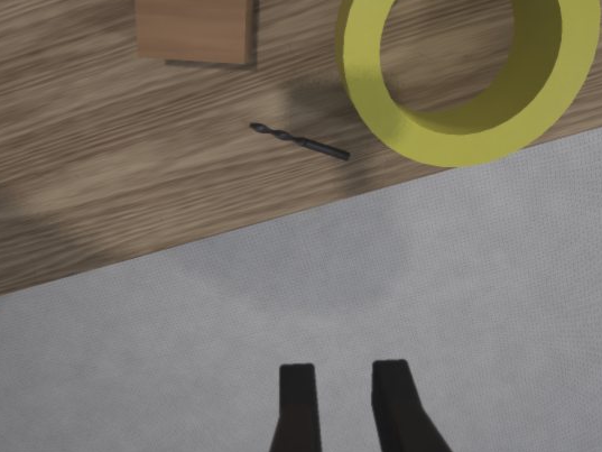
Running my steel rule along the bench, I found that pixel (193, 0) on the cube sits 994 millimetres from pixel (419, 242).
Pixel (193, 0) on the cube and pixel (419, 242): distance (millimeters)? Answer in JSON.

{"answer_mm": 994}

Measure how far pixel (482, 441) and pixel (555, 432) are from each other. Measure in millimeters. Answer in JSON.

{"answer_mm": 192}

